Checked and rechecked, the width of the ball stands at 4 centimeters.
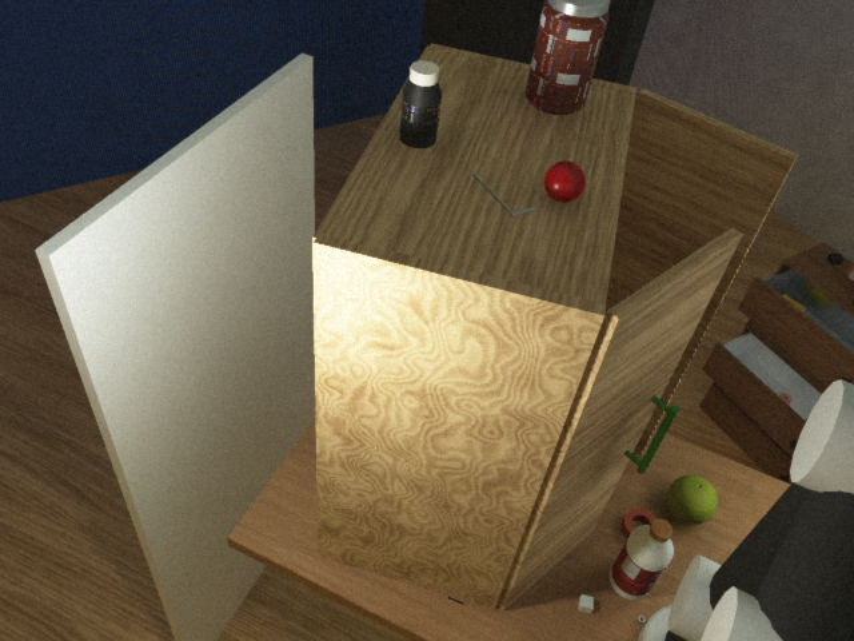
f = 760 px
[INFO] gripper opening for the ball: 4 centimeters
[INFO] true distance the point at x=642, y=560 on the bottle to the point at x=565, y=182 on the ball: 59.9 centimeters
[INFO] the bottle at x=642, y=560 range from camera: 108.4 centimeters
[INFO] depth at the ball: 76.6 centimeters
